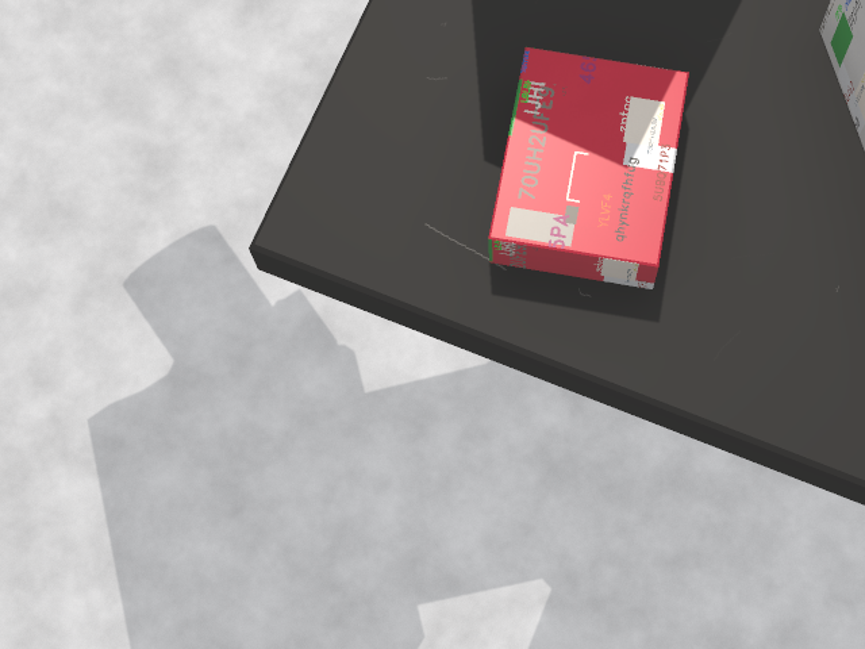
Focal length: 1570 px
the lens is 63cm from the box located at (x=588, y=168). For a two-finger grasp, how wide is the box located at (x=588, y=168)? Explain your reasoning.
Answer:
Depth = 63.0 cm (given)
Edge pixels: (505, 153), (670, 181)
Size in the image = sqrt((670 - 505)**2 + (181 - 153)**2) = 167 px
Real size = depth * size in the image / focal length = 63.0 * 167 / 1570 = 6.7 cm
